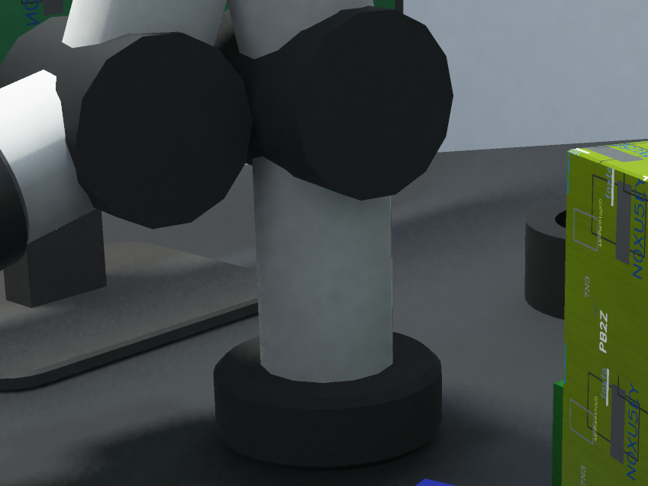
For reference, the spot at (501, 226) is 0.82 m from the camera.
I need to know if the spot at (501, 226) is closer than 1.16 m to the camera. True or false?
true
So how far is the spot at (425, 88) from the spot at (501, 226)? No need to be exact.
~0.33 m
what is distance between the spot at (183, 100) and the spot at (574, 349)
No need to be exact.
~0.17 m
